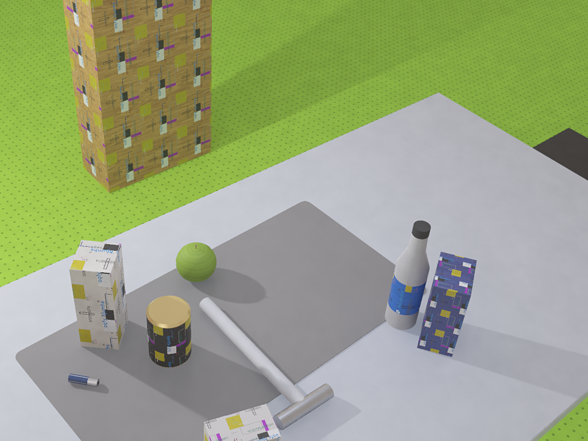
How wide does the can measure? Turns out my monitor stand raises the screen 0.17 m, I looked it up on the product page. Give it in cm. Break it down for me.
Distance ≈ 133.3 cm
Edge pixels: (147, 331), (190, 331)
Apparent size = 190 - 147 = 43 px
Focal length ≈ 790 px
Physical size = distance * apparent size / focal length = 133.3 * 43 / 790 = 7.3 cm
